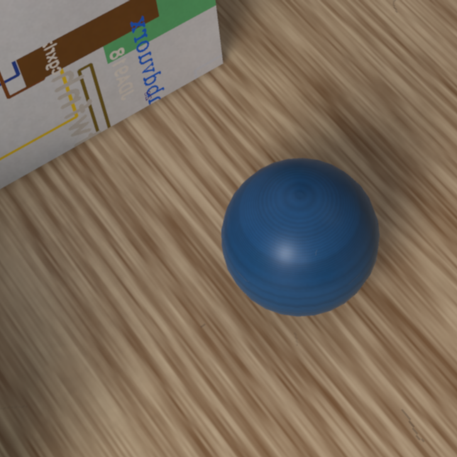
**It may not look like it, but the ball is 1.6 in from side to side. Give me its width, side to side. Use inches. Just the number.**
1.6

